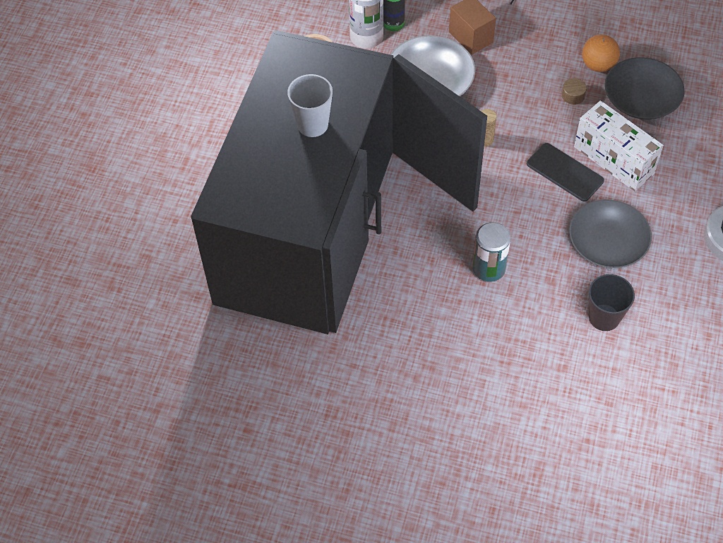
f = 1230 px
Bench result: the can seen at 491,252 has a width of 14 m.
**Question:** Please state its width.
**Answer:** 14 m can't be right. It looks like about 0.06 m.

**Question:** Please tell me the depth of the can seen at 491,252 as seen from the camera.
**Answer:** Close to 2.34 m.

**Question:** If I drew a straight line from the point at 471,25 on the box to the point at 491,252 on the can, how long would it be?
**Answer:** I'd say 0.61 m.

